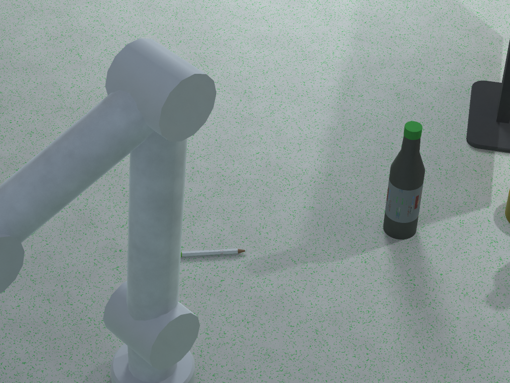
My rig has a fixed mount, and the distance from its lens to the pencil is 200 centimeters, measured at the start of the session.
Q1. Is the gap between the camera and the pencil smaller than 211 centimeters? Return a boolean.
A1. True

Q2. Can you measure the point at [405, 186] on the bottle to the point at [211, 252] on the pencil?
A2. 31 centimeters

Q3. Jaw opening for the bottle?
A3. 5 centimeters

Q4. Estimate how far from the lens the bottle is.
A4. 198 centimeters

